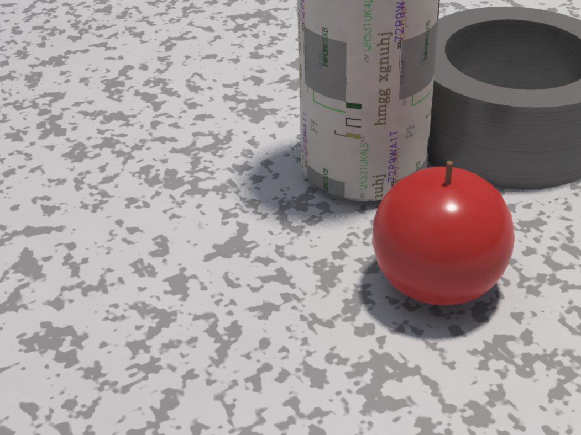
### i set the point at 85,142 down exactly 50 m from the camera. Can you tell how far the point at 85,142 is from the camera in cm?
That 50 m doesn't fit this picture. I'd estimate 50.5 centimeters.

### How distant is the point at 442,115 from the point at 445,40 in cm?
Approximately 5.2 centimeters.

